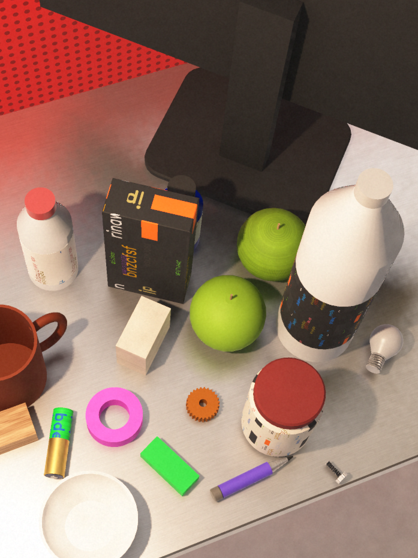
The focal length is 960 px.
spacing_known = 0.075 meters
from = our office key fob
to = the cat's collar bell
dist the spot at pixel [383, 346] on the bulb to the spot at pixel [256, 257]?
0.167 meters.
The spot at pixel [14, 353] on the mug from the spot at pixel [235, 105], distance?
0.36 meters.
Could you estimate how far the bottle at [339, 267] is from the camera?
0.846 meters.
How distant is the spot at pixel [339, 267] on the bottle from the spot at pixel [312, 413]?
0.156 meters.
